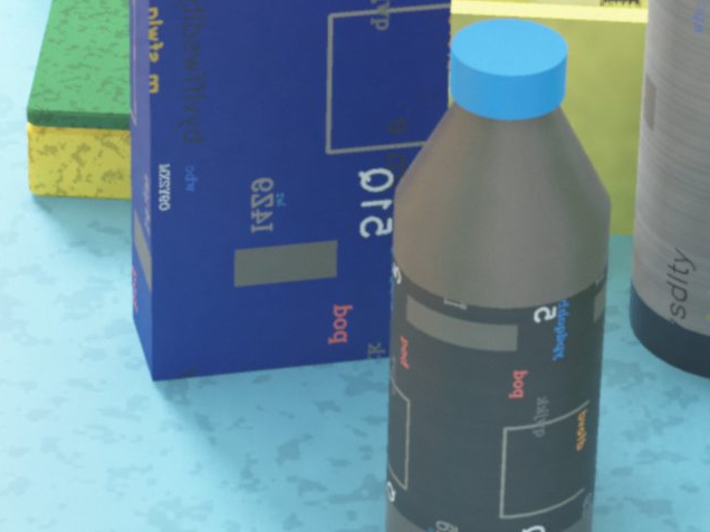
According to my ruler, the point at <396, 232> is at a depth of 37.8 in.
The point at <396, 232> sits 37.8 in from the camera.
